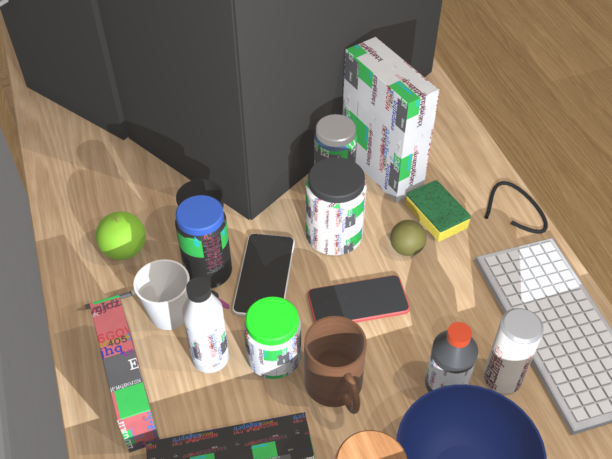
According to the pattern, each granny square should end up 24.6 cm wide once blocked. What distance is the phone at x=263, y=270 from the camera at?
119.5 cm

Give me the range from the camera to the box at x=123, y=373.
98.9 cm

